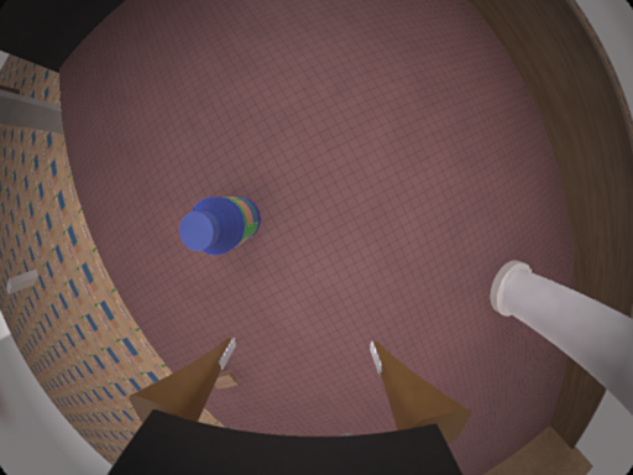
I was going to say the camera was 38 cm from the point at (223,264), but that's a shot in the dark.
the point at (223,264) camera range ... 29 cm.
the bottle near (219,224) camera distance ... 18 cm.
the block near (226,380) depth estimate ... 30 cm.
